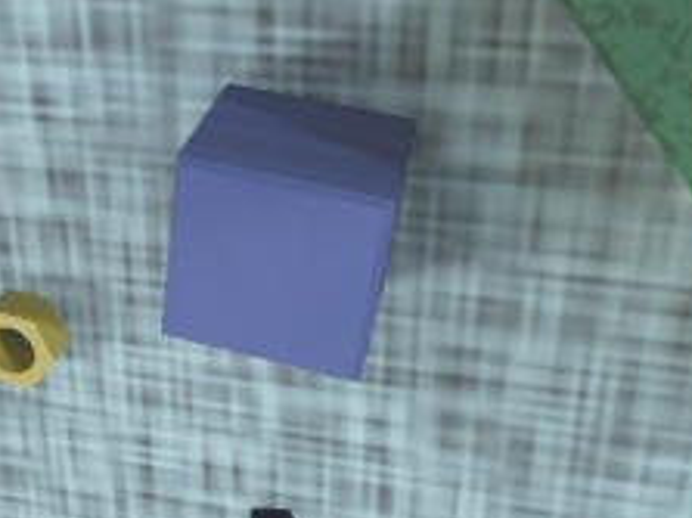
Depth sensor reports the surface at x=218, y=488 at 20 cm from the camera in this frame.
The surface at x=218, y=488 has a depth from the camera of 20 cm.
